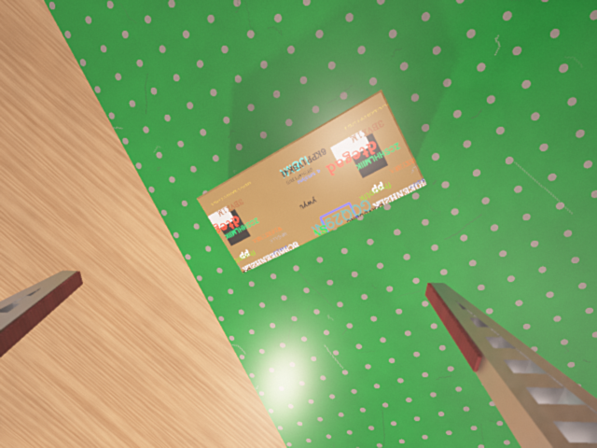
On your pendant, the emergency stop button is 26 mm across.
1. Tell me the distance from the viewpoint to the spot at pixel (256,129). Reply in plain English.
It's 194 mm away.
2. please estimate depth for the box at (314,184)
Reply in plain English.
Maybe 153 mm.
